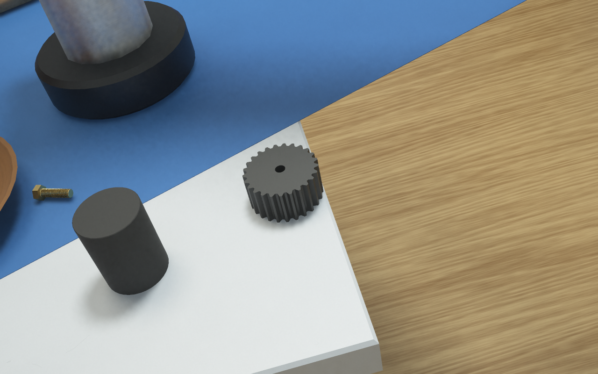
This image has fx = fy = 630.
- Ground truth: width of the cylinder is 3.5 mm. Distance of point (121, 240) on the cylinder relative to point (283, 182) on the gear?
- 9.6 cm
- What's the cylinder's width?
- About 3.5 cm, going by the photo. Is 3.5 mm a typo?
